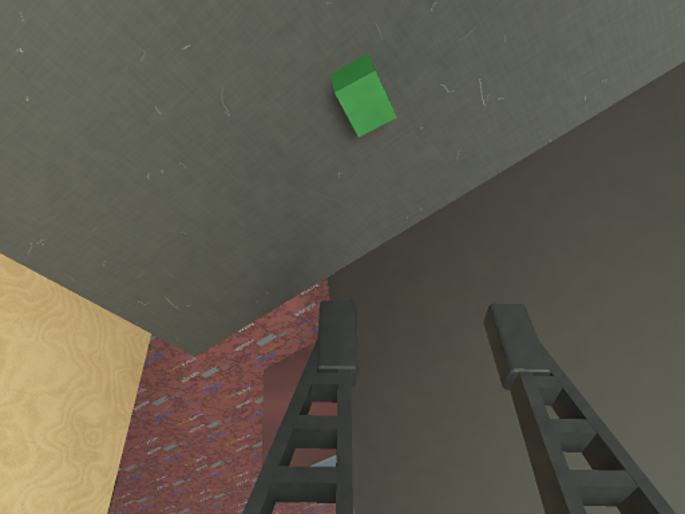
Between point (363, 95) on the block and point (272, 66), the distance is 8 cm.
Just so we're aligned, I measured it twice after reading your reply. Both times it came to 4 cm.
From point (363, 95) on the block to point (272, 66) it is 4 cm.
